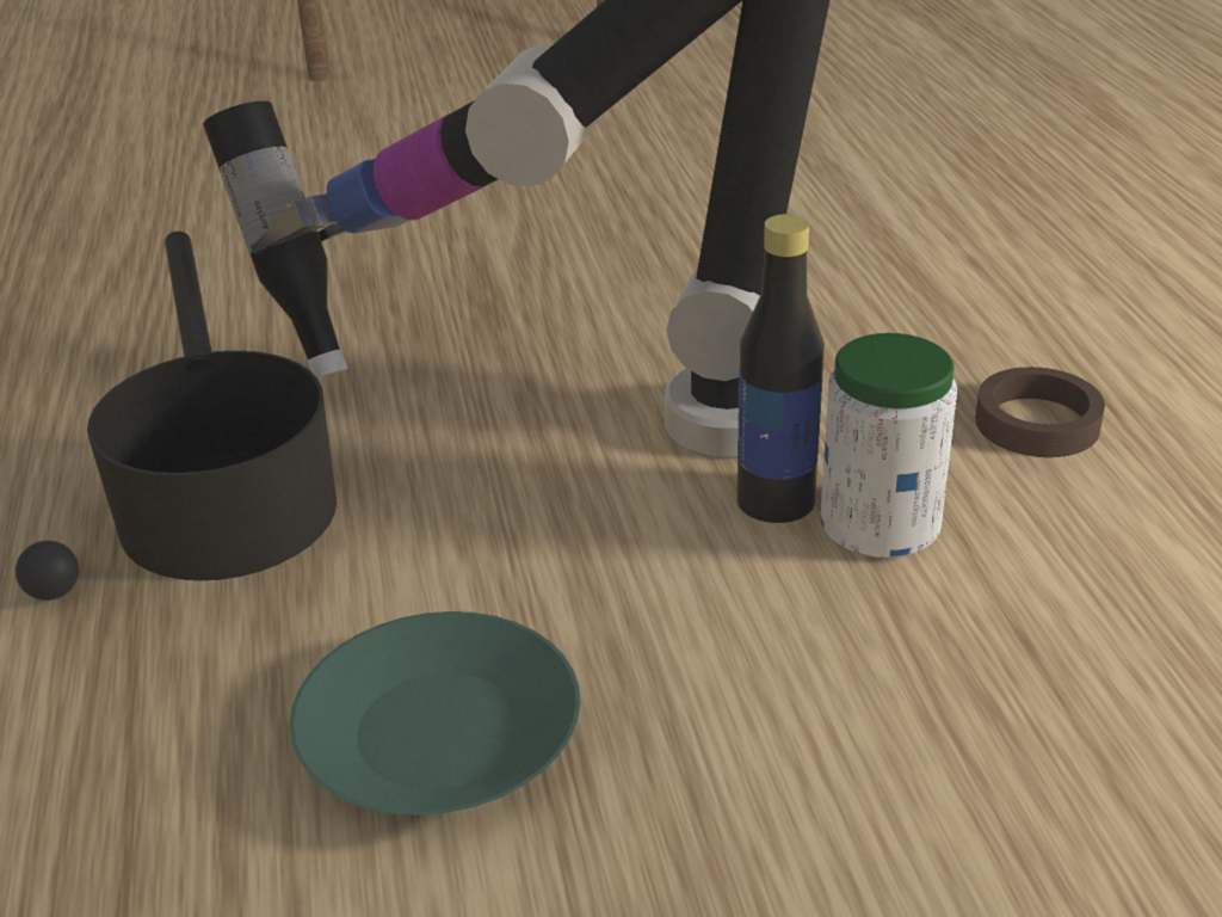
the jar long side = 16 cm
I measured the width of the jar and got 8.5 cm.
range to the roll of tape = 118 cm
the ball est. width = 4.1 cm
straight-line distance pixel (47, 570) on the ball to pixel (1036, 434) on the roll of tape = 74 cm
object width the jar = 8.5 cm
